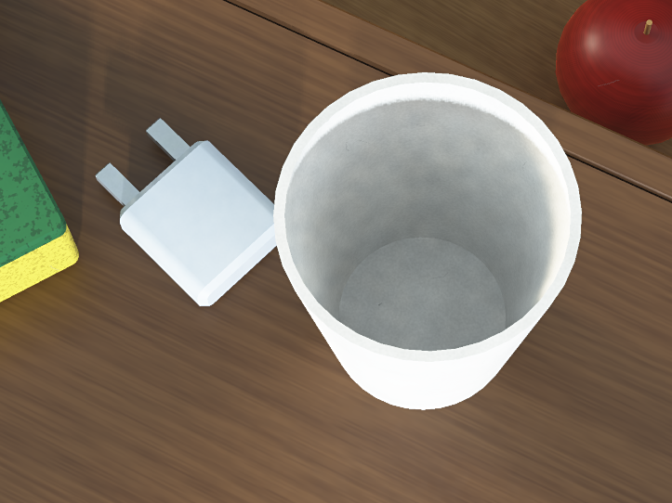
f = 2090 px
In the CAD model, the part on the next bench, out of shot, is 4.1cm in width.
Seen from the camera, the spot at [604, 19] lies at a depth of 90.6cm.
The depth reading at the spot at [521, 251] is 62.6cm.
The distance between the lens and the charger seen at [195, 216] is 65.8cm.
